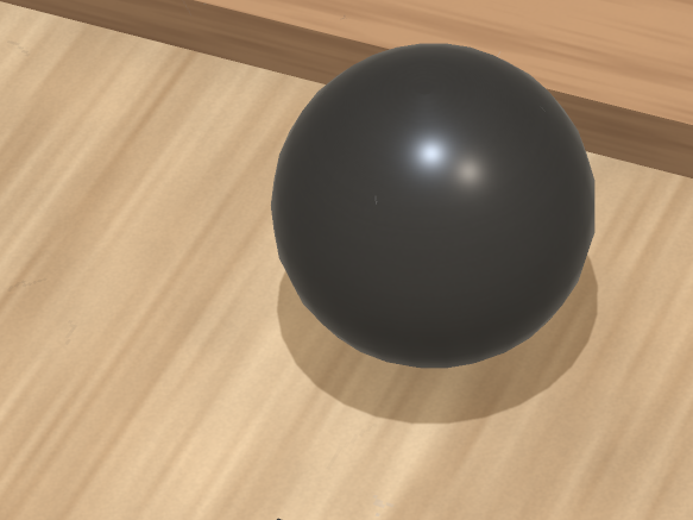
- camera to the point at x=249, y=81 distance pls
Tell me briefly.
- It's roughly 60cm from the lens.
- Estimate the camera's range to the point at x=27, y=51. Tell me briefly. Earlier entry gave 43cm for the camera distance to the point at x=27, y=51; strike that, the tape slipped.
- I'd say 61cm.
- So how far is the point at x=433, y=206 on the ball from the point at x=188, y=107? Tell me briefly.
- That's roughly 10cm.
